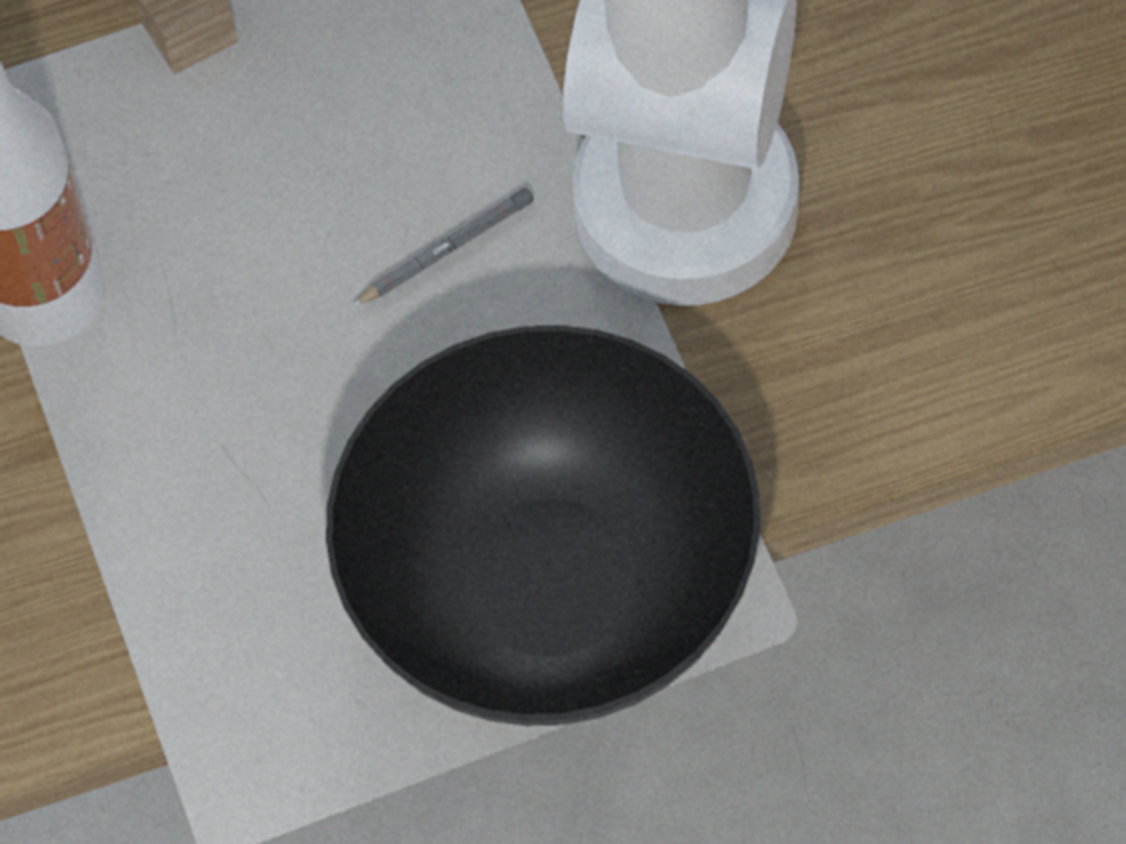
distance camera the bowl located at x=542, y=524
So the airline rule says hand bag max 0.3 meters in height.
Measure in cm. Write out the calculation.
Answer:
Physical span ≈ 19.6 cm
Edges: (325, 525), (759, 525)
Span in pixels = 759 - 325 = 434 px
Focal length ≈ 3900 px
Distance from the camera = focal length * physical span / span in pixels = 3900 * 19.6 / 434 = 176.1 cm
